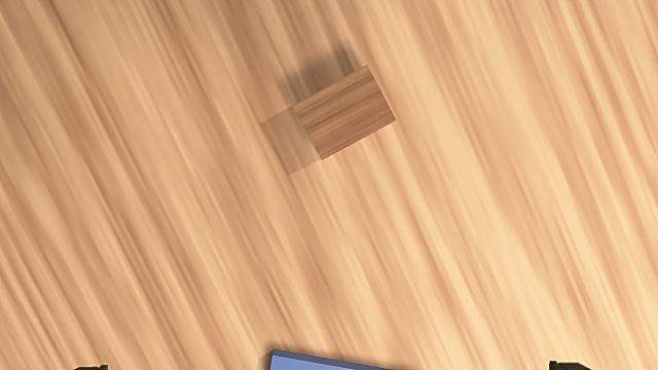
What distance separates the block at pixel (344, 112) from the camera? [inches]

Approx. 8.3 in

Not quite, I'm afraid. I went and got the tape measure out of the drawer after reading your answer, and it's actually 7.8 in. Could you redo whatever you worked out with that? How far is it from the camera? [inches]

7.8 in

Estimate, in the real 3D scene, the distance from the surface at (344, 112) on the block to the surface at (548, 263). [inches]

Approx. 4.1 in

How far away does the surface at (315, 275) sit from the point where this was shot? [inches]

Approx. 8.7 in

